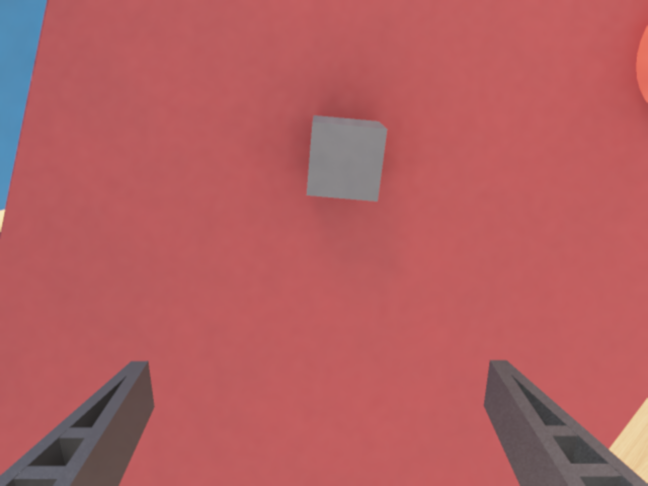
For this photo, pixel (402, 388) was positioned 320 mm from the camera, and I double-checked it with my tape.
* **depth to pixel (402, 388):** 320 mm
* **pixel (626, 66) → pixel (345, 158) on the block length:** 157 mm
